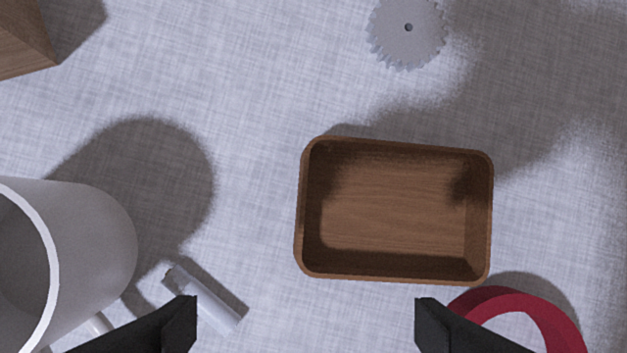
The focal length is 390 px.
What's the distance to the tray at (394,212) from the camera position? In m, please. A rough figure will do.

around 0.25 m

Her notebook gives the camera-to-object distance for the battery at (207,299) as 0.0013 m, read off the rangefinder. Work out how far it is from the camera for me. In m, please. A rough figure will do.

It looks closer to 0.22 m, so I'd double-check that 0.0013 m.

